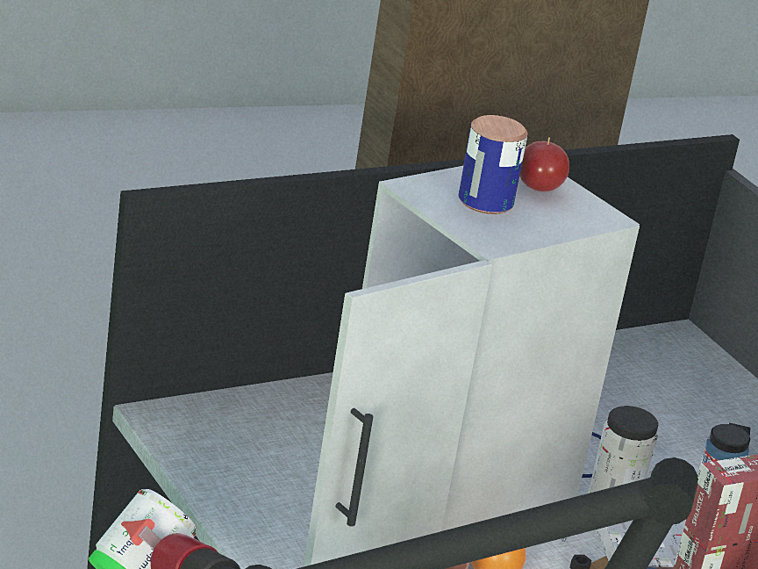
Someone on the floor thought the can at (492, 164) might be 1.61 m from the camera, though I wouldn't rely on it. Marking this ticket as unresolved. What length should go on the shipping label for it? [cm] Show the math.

Depth ≈ 270.1 cm
Edge pixels: (484, 213), (501, 116)
Size in pixels = sqrt((501 - 484)^2 + (213 - 116)^2) = 98 px
Focal length ≈ 2090 px
Actual size = depth * size in pixels / focal length = 270.1 * 98 / 2090 = 12.7 cm
